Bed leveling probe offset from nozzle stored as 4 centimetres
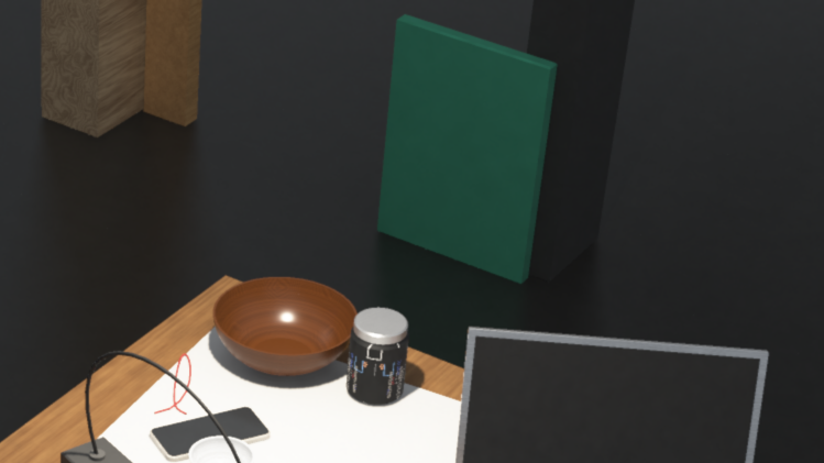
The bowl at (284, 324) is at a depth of 323 centimetres.
